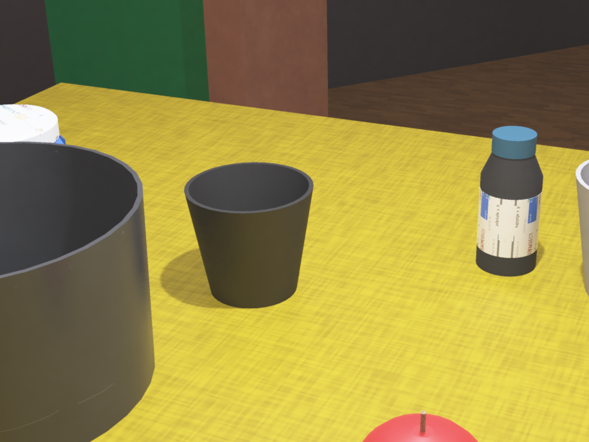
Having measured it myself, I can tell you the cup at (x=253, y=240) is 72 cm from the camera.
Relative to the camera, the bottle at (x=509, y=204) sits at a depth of 76.4 cm.
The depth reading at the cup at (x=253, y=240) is 72 cm.
